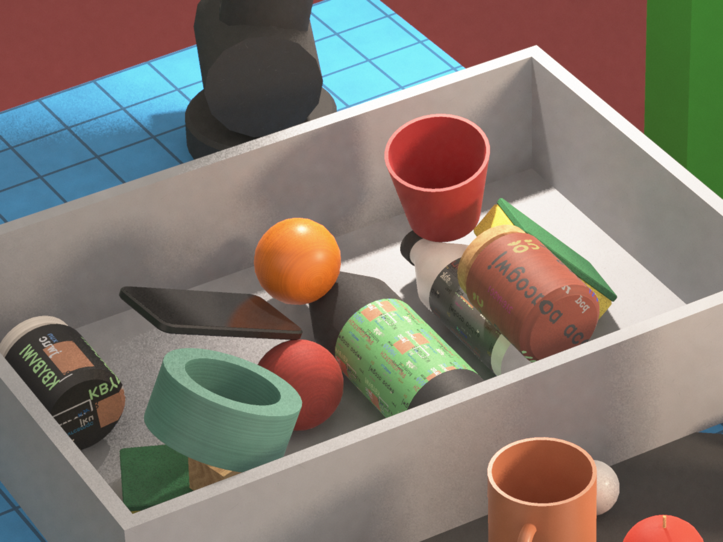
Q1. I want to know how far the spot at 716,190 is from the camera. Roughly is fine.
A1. 3.9m

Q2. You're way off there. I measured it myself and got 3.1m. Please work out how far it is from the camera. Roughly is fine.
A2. 3.1m

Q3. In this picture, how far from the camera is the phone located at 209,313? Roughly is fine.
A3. 2.1m

